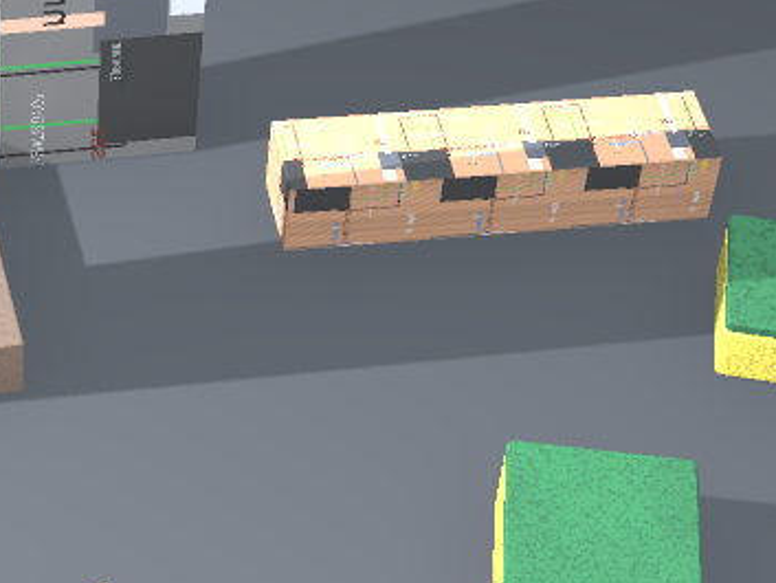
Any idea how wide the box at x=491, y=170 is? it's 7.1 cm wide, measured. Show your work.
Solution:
Physical size = 7.1 cm (your figure)
There's nothing to calculate: the width is 7.1 cm.
